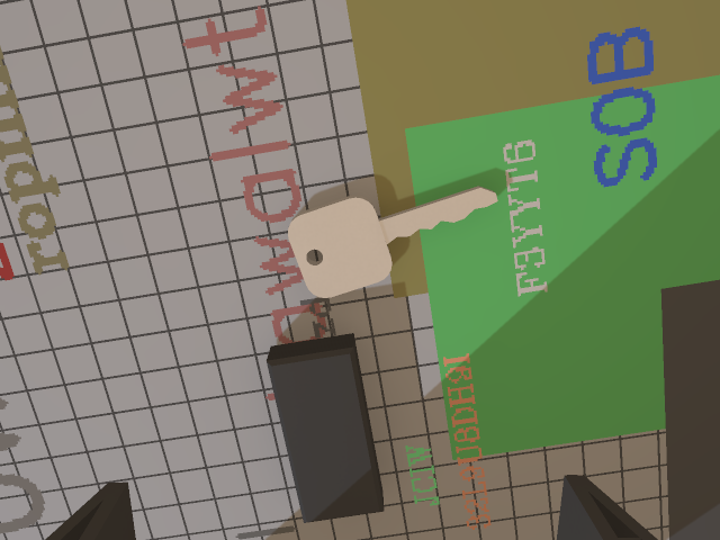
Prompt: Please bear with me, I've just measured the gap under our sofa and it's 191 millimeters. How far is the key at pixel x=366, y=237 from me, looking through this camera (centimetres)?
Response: 15.3

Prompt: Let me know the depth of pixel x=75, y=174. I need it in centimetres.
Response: 15.2

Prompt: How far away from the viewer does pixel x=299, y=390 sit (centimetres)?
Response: 15.7

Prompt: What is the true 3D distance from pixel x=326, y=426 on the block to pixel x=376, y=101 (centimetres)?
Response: 7.9

